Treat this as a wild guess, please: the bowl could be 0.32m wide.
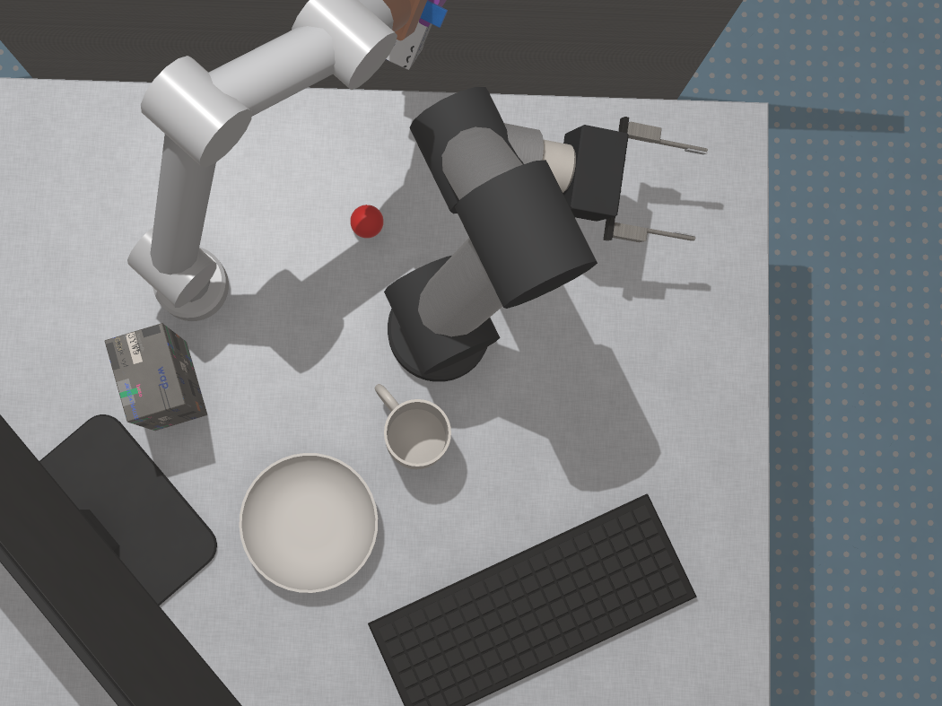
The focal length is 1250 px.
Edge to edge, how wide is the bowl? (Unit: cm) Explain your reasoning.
Depth: about 143.7 cm
Endpoints: (239, 522), (377, 522)
Apparent span = 377 - 239 = 138 px
Actual span = depth * apparent span / focal length = 143.7 * 138 / 1250 = 15.9 cm
